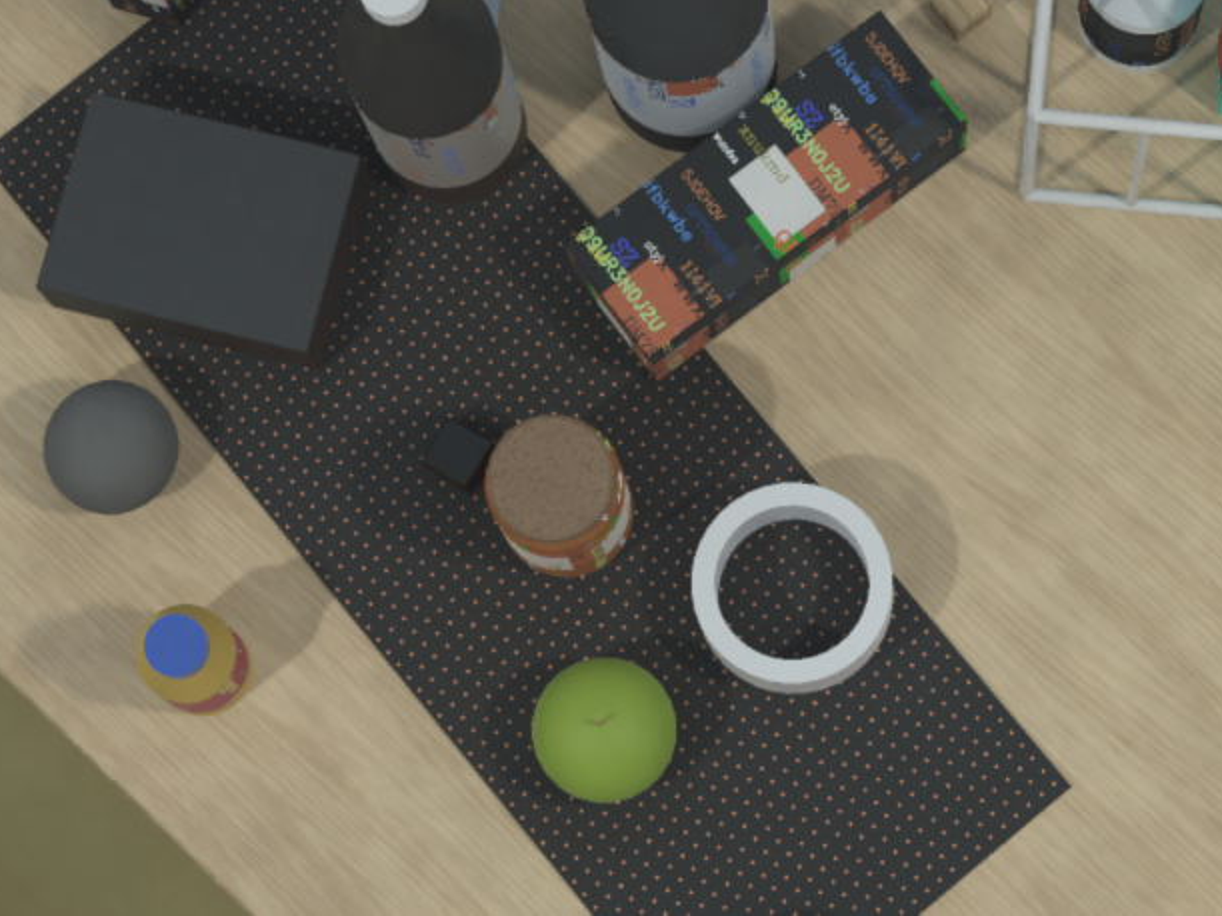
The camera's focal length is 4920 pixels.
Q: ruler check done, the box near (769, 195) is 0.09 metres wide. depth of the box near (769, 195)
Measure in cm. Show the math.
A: True size ≈ 9.0 cm (as stated)
Opposite edges: (720, 128), (818, 259)
Size in the image = √((818 − 720)² + (259 − 128)²) = 164 px
Depth = focal length × true size ÷ size in the image = 4920 × 9.0 ÷ 164 = 270.0 cm
